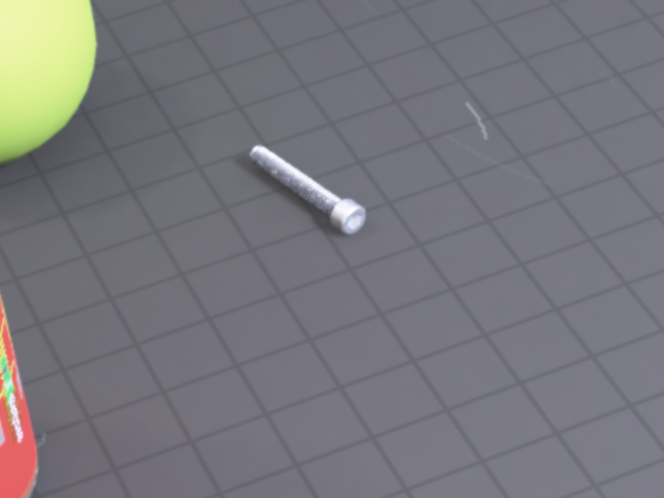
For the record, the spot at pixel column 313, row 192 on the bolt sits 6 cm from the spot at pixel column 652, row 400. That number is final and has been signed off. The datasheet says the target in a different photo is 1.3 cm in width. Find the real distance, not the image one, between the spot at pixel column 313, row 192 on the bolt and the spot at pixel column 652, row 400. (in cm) 6 cm
